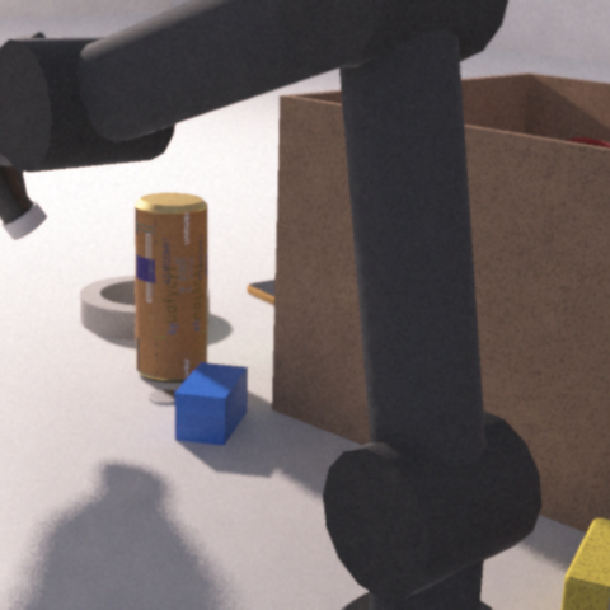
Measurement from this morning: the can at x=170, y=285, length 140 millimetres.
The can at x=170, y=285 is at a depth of 829 millimetres.
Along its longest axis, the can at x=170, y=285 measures 140 millimetres.
